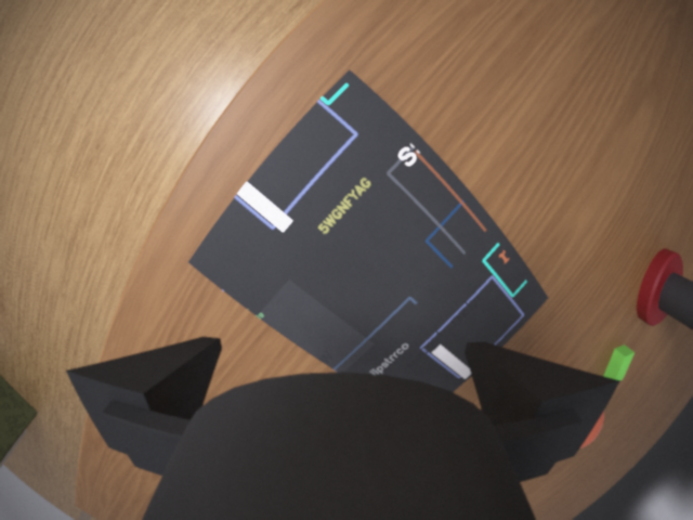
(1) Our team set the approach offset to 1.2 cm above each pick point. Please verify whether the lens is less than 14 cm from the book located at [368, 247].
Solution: nope
